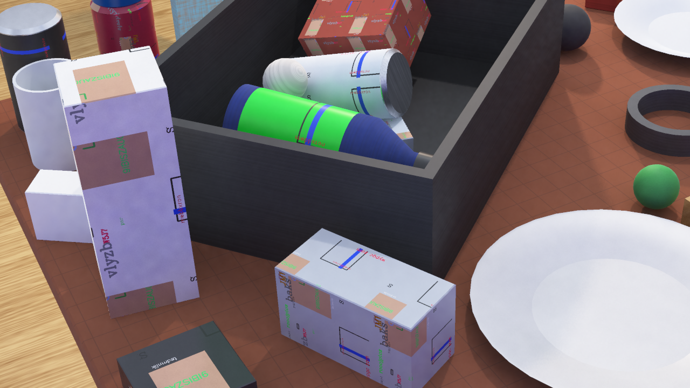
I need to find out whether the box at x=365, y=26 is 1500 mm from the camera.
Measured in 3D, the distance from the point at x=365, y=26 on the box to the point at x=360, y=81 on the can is 87 mm.
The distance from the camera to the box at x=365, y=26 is 1087 mm.
